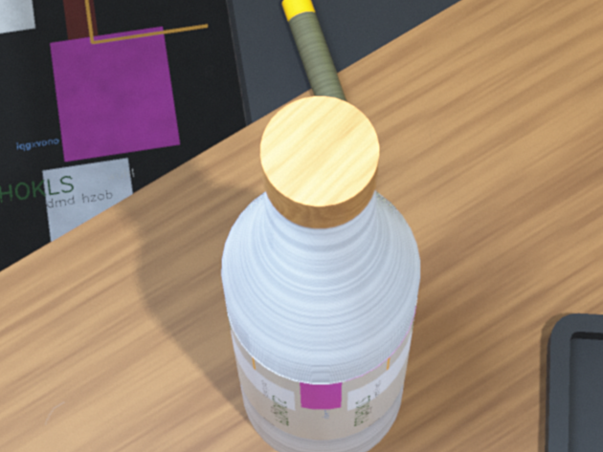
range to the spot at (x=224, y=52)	1.762 meters
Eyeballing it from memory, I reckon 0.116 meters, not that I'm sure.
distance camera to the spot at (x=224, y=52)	1.762 meters
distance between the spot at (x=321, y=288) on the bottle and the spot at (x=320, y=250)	0.025 meters
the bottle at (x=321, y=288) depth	0.506 meters
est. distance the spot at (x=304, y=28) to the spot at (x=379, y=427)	0.167 meters
